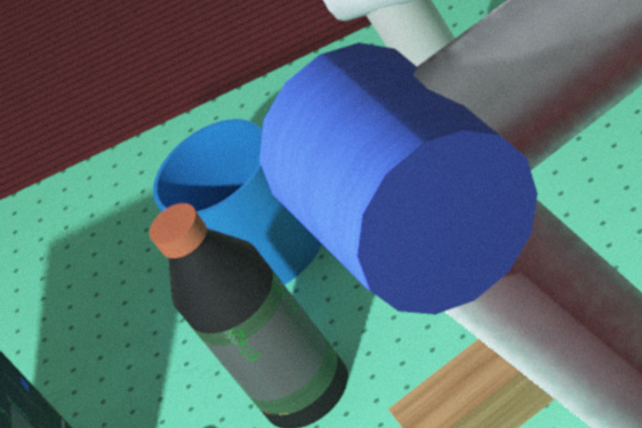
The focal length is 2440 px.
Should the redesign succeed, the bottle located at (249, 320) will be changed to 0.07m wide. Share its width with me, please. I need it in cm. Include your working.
Depth: about 143.5 cm
Endpoints: (204, 343), (282, 283)
Apparent size = sqrt((282 - 204)^2 + (343 - 283)^2) = 98 px
Actual size = depth * apparent size / focal length = 143.5 * 98 / 2440 = 5.8 cm
